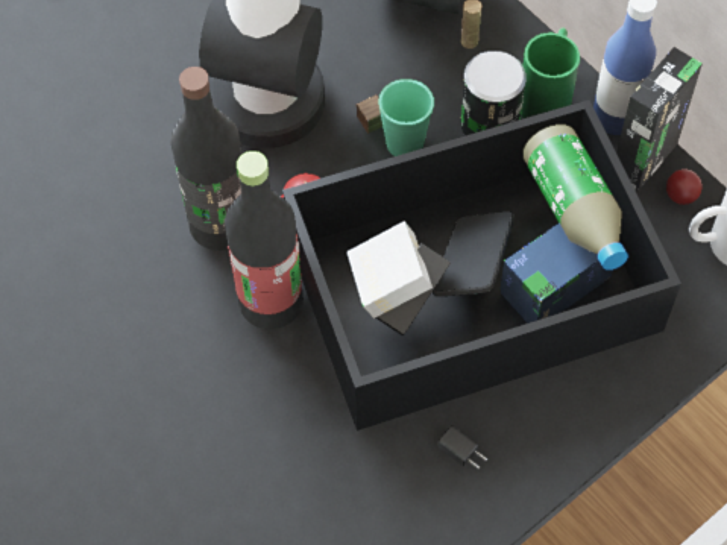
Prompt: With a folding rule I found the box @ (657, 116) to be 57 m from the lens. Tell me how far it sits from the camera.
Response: Roughly 1.73 m. The 57 m figure must have the wrong number or unit.

